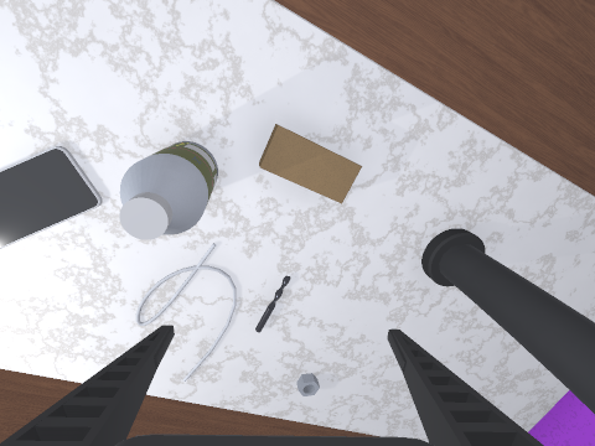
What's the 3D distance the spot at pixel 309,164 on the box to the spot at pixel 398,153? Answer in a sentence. Taking depth into account, the spot at pixel 309,164 on the box and the spot at pixel 398,153 are 12.8cm apart.
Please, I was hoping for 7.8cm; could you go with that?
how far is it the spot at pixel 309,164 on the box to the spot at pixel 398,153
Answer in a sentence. As the crow flies, the spot at pixel 309,164 on the box to the spot at pixel 398,153 is 12.8cm.
